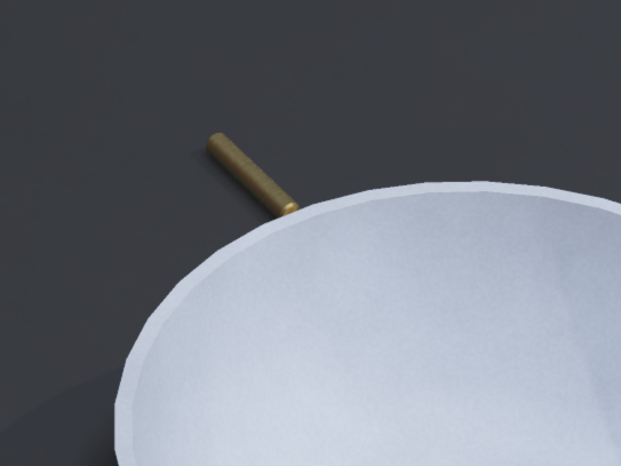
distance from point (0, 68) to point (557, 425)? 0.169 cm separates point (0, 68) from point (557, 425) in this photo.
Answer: That 0.169 cm doesn't fit this picture. I'd estimate 0.169 m.
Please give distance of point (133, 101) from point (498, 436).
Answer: 0.133 m
